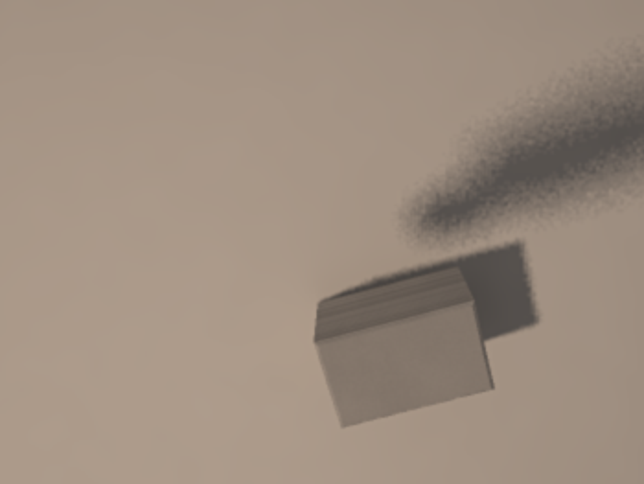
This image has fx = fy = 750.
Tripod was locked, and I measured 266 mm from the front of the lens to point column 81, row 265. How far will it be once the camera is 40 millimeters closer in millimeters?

226 millimeters

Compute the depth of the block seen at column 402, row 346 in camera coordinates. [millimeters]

about 229 millimeters

